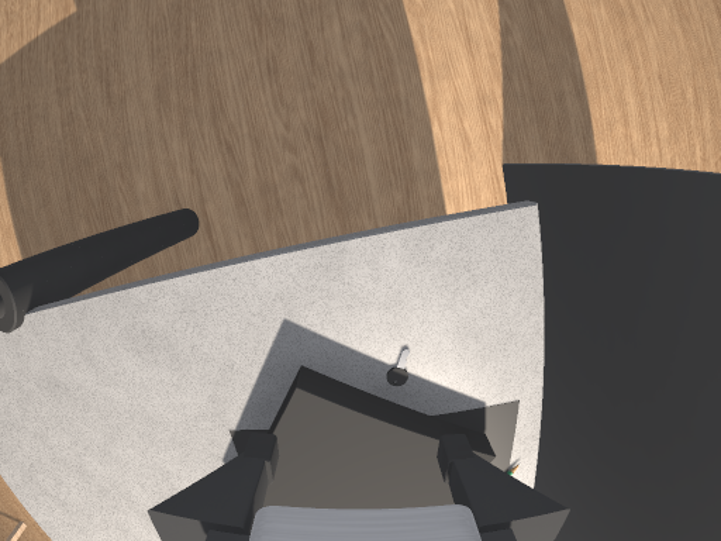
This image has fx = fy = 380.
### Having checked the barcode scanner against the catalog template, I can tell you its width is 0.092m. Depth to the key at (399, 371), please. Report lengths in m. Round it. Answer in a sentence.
I'd estimate 0.4m.

